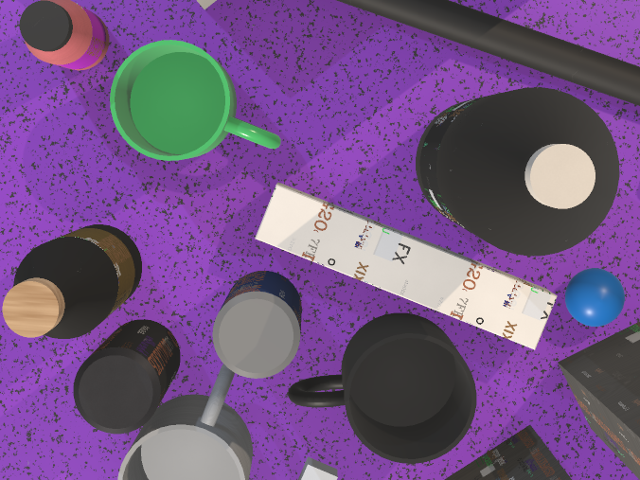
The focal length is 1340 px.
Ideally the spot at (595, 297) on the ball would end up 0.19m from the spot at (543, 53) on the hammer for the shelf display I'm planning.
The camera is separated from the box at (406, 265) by 0.89m.
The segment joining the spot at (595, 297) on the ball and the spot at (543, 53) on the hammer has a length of 0.17m.
